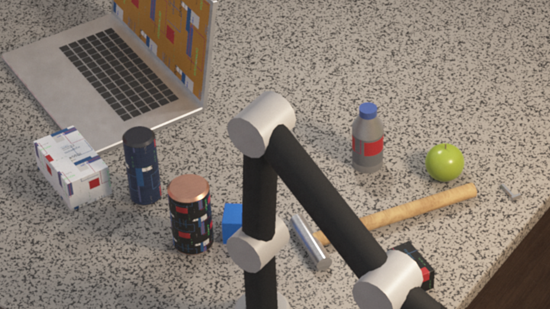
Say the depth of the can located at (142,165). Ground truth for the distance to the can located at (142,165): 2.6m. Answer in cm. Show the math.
Depth = 260.0 cm (from the question)
So the depth is 260.0 cm.
